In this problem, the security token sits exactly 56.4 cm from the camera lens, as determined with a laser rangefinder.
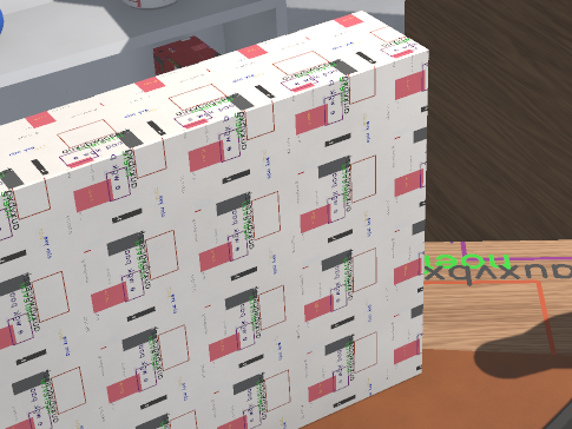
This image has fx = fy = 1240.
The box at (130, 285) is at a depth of 55.5 cm.
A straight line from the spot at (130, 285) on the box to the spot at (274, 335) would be 9.5 cm long.
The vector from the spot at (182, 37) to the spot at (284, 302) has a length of 106 cm.
